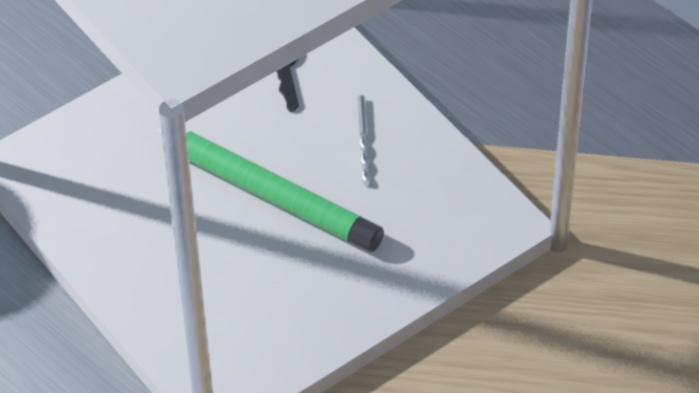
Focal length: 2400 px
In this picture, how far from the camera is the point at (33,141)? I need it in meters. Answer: 1.26
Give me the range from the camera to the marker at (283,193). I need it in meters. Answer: 1.22
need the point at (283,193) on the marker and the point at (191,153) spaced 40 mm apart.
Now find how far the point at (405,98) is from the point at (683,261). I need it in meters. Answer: 0.17
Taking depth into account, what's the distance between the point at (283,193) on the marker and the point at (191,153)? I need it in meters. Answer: 0.06
